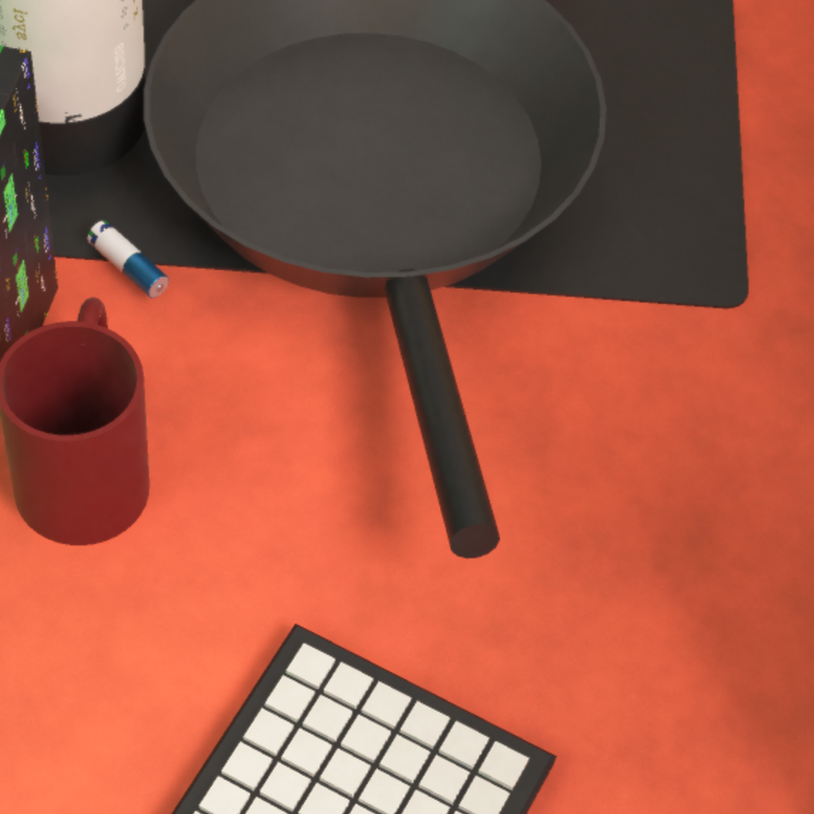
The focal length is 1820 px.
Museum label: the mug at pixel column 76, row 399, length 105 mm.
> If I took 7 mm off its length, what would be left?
98 mm
